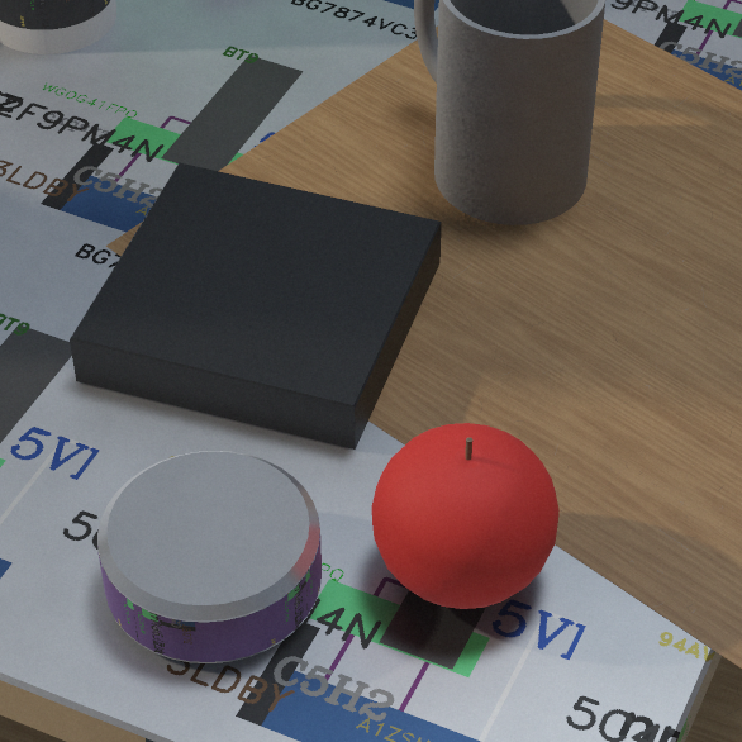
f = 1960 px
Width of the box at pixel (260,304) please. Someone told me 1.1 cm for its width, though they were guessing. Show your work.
Depth ≈ 85.3 cm
Opposite edges: (115, 266), (405, 337)
Apparent size = √((405 - 115)² + (337 - 266)²) = 299 px
Actual size = depth · apparent size / focal length = 85.3 · 299 / 1960 = 13.0 cm
